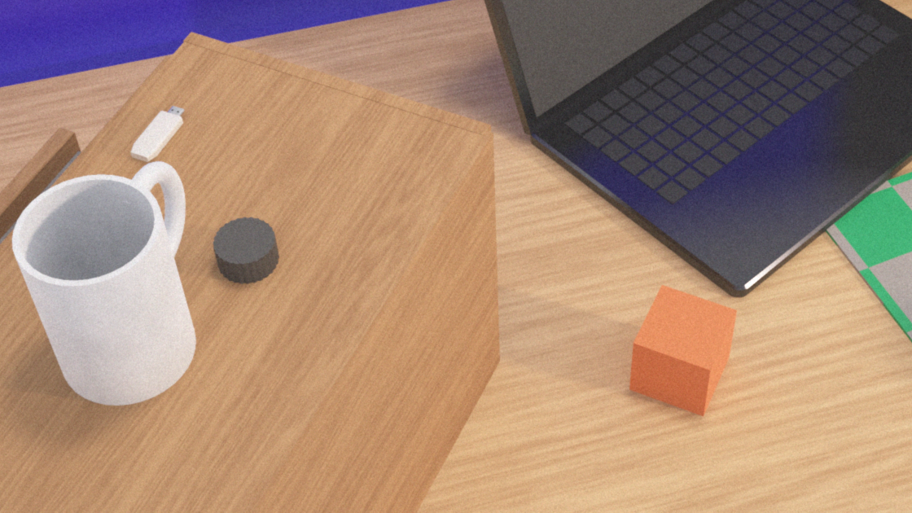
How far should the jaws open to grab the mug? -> Roughly 2.5in.
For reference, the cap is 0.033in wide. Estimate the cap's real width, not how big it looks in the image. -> Roughly 1.2in. The 0.033in figure must have the wrong number or unit.
